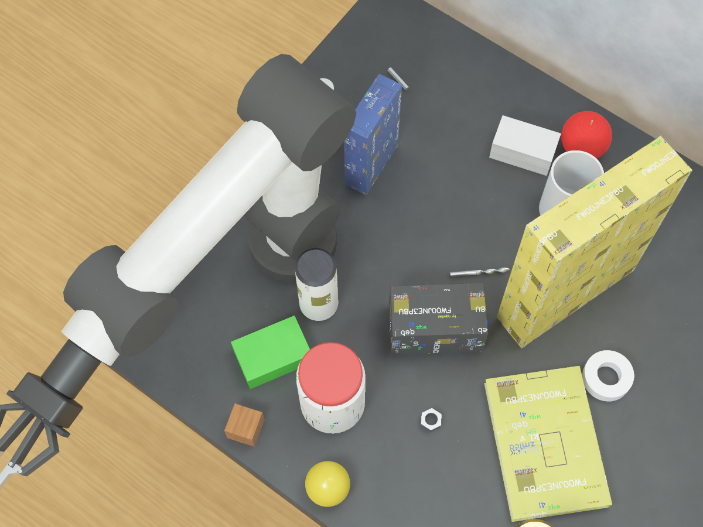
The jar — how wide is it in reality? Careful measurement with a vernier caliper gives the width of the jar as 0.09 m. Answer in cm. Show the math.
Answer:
Real span: about 9.0 cm, as given
No estimate is needed, so the answer is 9.0 cm.
